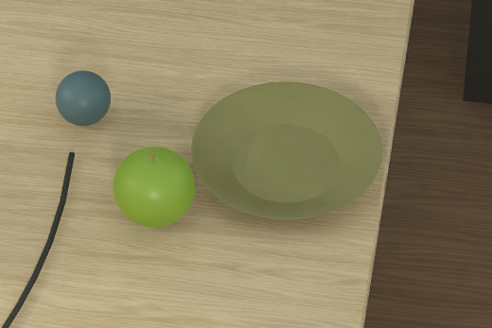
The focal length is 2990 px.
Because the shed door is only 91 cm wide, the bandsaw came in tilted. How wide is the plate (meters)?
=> 0.19
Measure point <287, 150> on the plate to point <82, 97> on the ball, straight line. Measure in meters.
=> 0.21
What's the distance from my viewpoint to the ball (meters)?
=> 3.03
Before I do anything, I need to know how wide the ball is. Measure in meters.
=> 0.06
